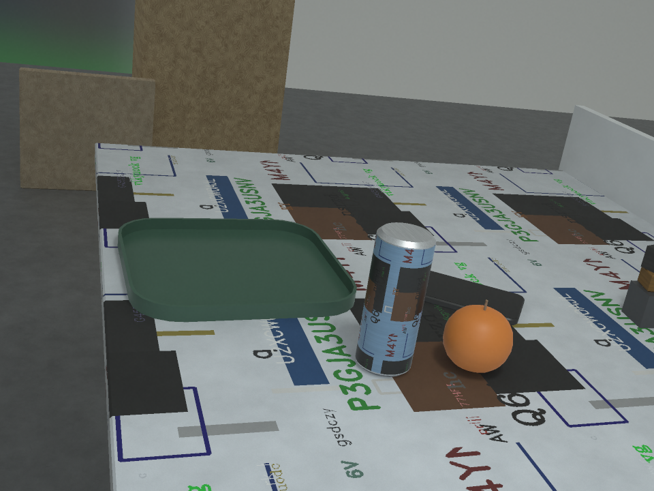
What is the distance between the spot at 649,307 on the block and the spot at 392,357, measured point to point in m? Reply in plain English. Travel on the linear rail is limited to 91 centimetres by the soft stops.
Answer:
About 0.355 metres apart.
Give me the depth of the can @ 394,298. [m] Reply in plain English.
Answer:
It's 0.679 metres away.
